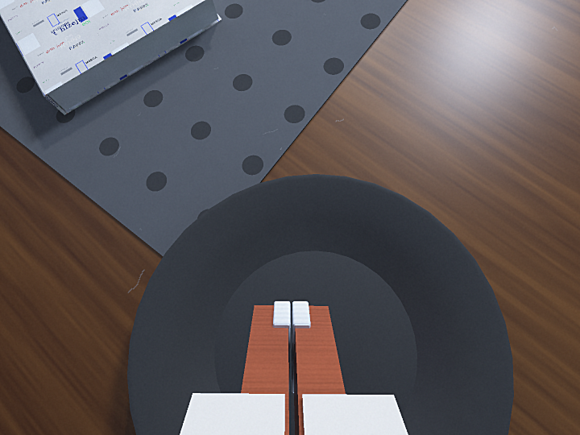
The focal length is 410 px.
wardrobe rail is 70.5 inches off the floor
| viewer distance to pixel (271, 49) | 12 inches |
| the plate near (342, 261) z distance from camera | 9.7 inches |
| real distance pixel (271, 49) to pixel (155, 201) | 5.6 inches |
